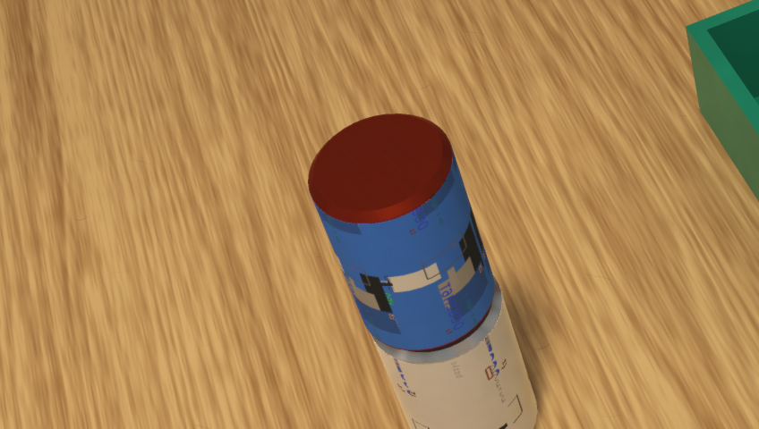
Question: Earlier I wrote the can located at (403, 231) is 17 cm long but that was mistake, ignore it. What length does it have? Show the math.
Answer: Distance from the camera: about 88.6 cm
Edges: (360, 121), (452, 342)
Apparent span = sqrt((452 - 360)^2 + (342 - 121)^2) = 239 px
Focal length: about 1730 px
True span = distance from the camera * apparent span / focal length = 88.6 * 239 / 1730 = 12.2 cm
